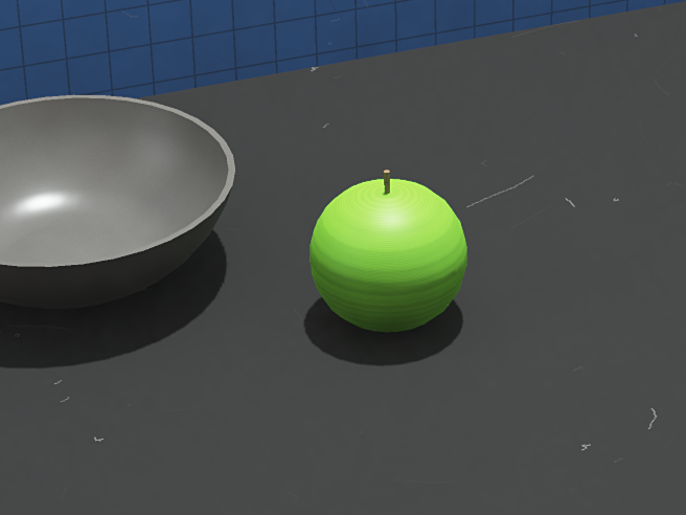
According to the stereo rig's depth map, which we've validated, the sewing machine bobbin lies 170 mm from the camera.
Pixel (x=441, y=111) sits 1295 mm from the camera.
